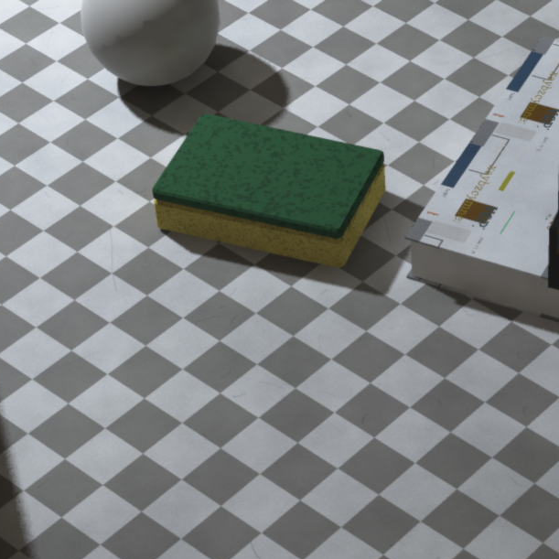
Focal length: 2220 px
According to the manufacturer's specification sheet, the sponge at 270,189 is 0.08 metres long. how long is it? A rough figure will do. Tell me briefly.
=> The true length of the sponge at 270,189, not its pixel size, is 0.08 metres.
